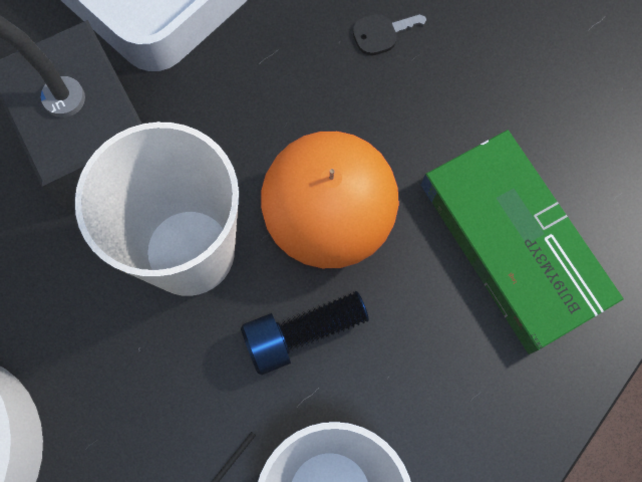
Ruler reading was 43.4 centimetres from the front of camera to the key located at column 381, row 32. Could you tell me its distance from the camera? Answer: 43.4 centimetres from the camera.
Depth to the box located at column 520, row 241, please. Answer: Depth: 38.5 centimetres.
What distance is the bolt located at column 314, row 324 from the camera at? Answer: The depth is 37.2 centimetres.
